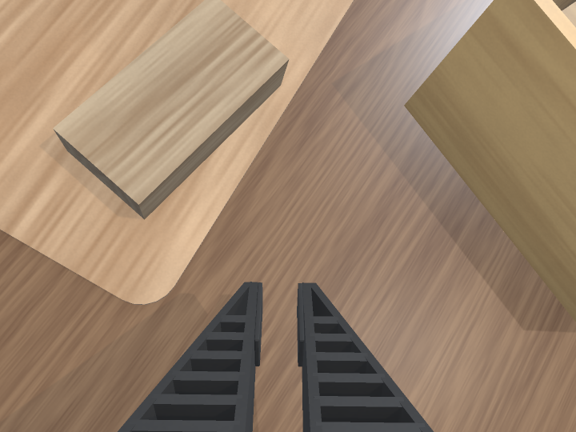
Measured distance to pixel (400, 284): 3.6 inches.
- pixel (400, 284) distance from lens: 3.6 inches
